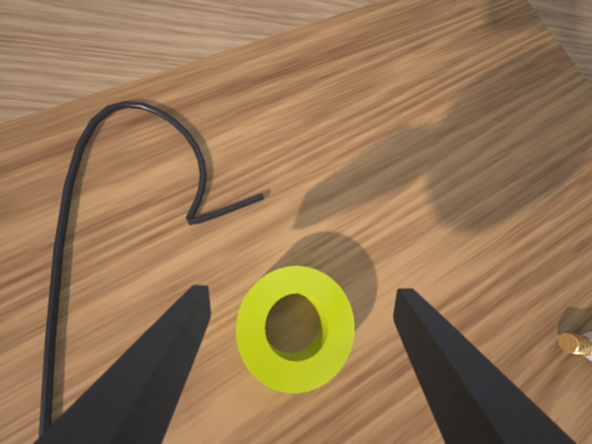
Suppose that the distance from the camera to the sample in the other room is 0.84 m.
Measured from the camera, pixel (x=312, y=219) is 0.175 m away.
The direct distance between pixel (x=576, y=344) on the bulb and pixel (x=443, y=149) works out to 0.143 m.
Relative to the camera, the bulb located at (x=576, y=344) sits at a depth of 0.17 m.
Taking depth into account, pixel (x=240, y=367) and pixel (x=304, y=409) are 0.04 m apart.
